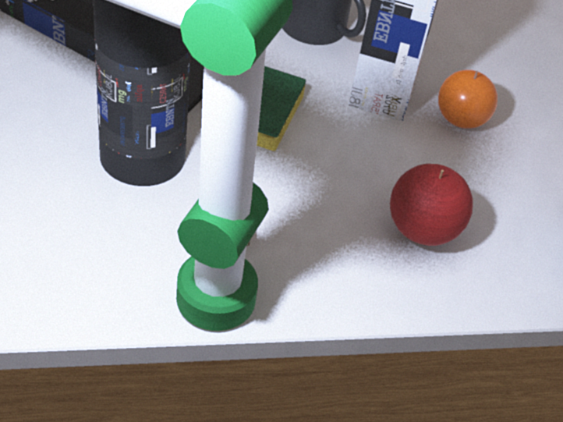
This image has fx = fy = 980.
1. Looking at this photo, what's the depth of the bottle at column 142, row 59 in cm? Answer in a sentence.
Along the camera's viewing axis, the bottle at column 142, row 59 is 88.4 cm out.
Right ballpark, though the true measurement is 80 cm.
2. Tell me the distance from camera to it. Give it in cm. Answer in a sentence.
The camera sees the bottle at column 142, row 59 at a depth of 80 cm.
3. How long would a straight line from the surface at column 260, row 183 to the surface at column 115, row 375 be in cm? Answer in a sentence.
As the crow flies, the surface at column 260, row 183 to the surface at column 115, row 375 is 83.3 cm.
